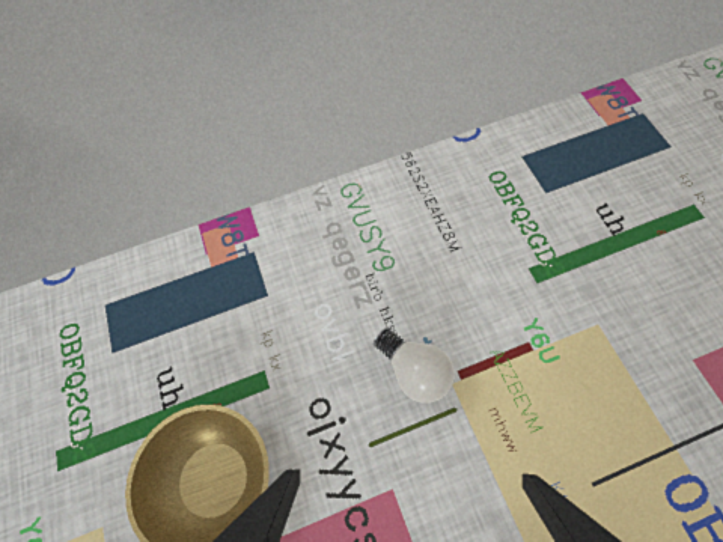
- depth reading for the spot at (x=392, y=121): 137 centimetres
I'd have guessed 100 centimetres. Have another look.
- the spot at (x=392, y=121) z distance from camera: 137 centimetres
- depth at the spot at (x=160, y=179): 134 centimetres
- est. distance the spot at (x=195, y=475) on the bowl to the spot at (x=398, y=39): 150 centimetres
